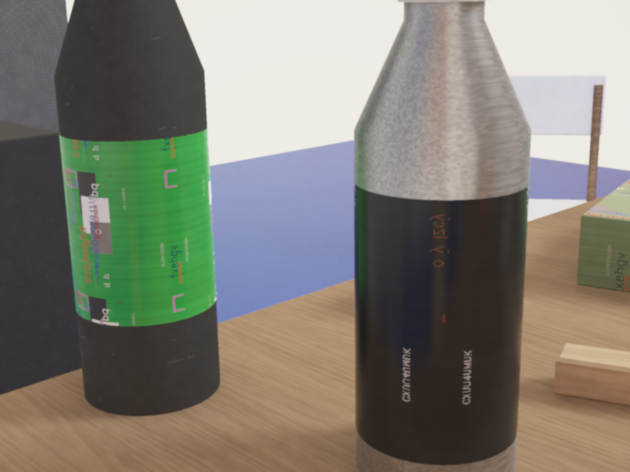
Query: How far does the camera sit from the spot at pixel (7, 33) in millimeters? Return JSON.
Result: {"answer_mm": 3194}
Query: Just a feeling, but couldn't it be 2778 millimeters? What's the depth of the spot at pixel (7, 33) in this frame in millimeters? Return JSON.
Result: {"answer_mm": 3194}
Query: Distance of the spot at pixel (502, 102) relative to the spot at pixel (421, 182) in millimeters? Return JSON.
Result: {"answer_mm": 36}
